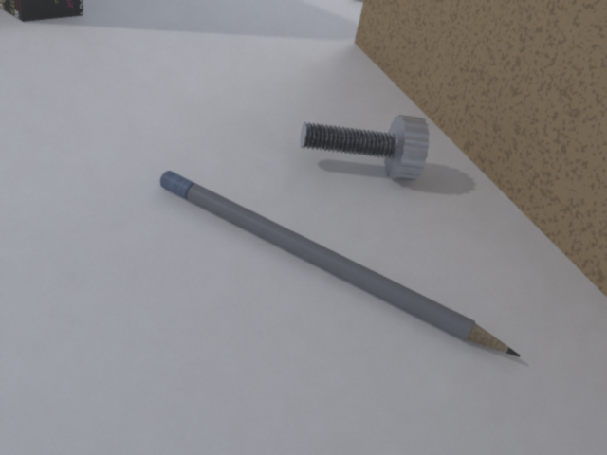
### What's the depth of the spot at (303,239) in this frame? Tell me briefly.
Roughly 212 mm.

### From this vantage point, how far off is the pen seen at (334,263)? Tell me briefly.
Looks like 206 mm.

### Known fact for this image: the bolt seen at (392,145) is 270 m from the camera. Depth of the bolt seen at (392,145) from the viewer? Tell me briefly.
I think there's been a mix-up: it looks like 267 mm, not 270 m.

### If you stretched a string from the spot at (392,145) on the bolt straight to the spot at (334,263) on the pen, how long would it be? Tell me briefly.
Just about 83 mm.

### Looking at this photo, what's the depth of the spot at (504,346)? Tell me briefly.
The depth is 188 mm.

